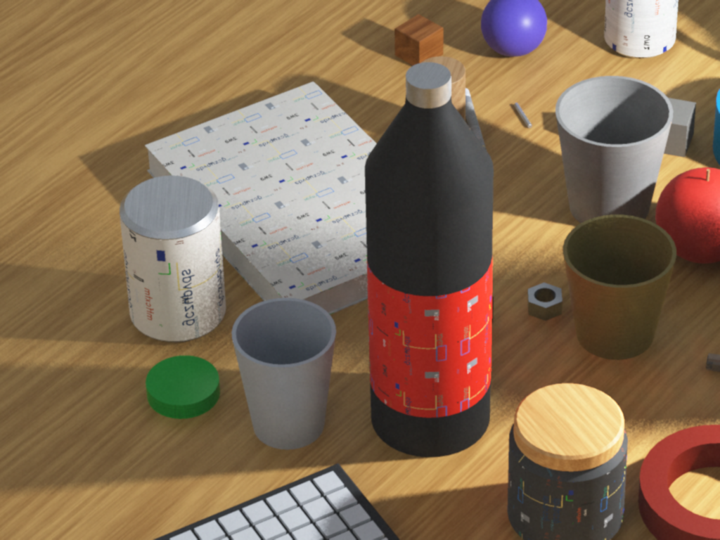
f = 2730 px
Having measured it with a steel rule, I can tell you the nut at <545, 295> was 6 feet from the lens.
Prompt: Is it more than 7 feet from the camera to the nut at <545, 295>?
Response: no

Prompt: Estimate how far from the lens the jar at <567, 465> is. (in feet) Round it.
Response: 5 feet.

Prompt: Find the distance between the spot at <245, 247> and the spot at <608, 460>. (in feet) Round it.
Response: I get 1 foot.

